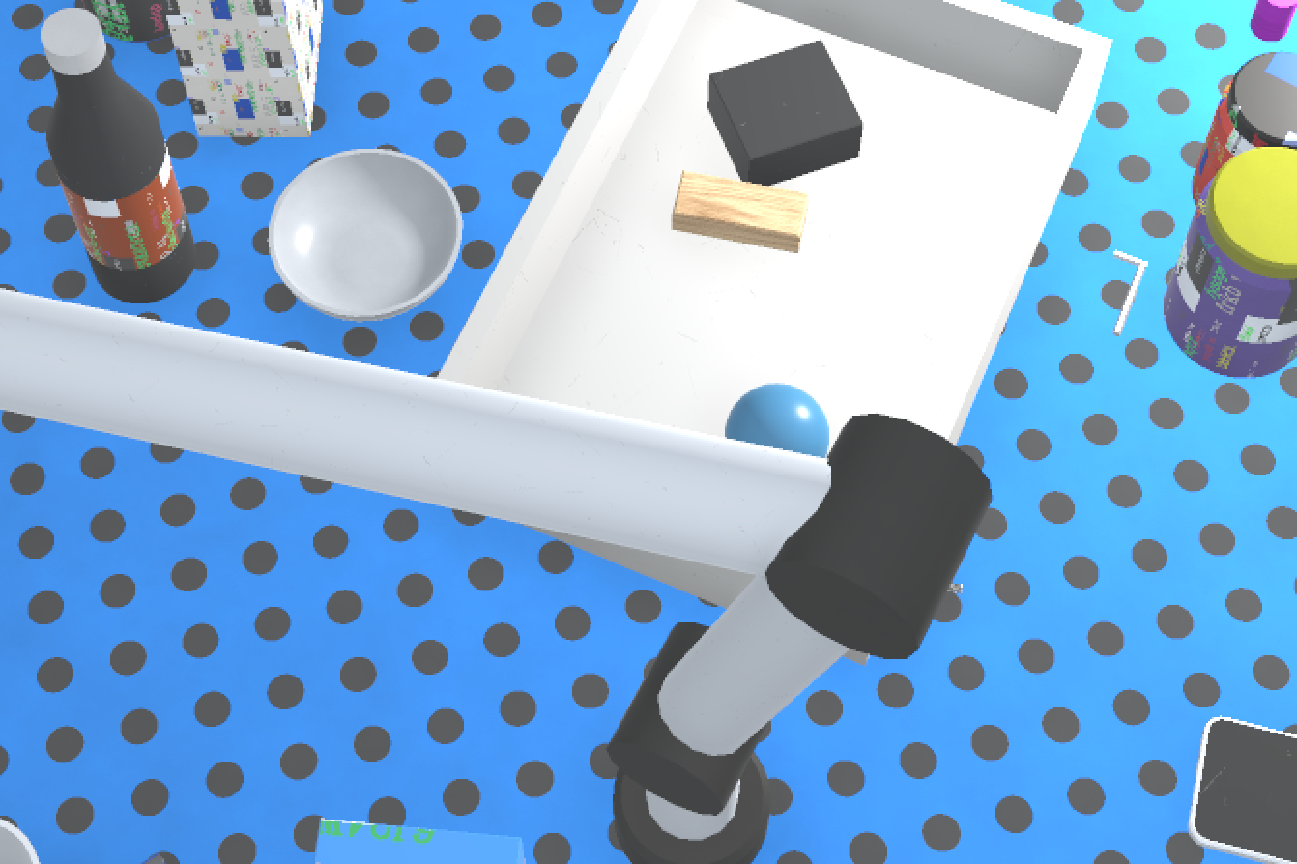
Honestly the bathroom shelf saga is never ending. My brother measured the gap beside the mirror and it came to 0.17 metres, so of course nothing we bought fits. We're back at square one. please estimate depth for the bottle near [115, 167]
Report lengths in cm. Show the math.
Real span ≈ 5.8 cm
Edge pixels: (56, 172), (163, 137)
Span in the image = sqrt((163 - 56)^2 + (172 - 137)^2) = 113 px
Focal length ≈ 2550 px
Distance = focal length * real span / span in the image = 2550 * 5.8 / 113 = 130.9 cm
